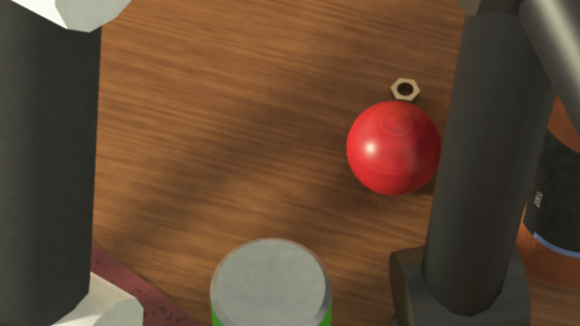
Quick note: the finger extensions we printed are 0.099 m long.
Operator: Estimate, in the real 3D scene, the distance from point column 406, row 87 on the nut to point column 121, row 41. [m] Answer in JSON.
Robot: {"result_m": 0.221}
